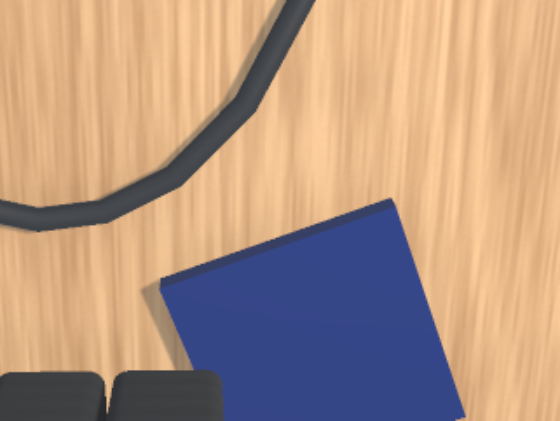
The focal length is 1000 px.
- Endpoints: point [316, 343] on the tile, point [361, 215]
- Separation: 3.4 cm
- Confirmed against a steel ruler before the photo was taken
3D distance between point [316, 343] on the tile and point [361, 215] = 3.4 cm.
